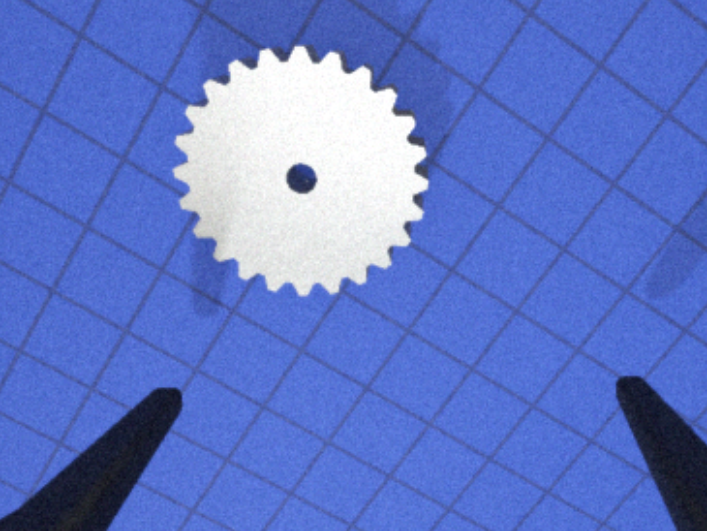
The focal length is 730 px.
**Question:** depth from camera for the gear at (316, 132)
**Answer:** roughly 0.141 meters

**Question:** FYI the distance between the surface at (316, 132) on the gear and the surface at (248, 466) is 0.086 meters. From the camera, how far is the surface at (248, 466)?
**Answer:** roughly 0.181 meters

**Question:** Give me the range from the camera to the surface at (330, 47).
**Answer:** roughly 0.146 meters

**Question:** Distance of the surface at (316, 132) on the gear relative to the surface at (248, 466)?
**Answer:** 0.086 meters

